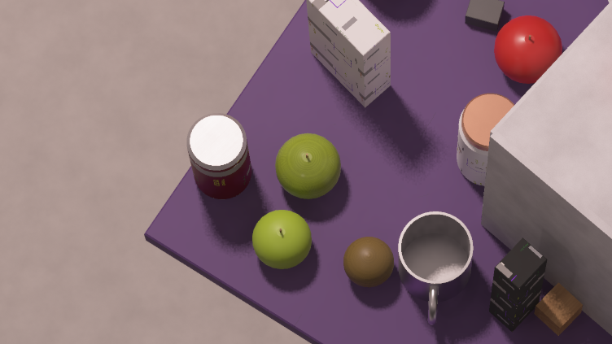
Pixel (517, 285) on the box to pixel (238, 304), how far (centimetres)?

~112 cm

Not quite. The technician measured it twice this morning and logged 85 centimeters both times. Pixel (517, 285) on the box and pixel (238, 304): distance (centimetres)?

It's 85 cm, as stated.

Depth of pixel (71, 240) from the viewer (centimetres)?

It's 308 cm away.

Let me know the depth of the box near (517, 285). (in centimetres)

That's 224 cm.

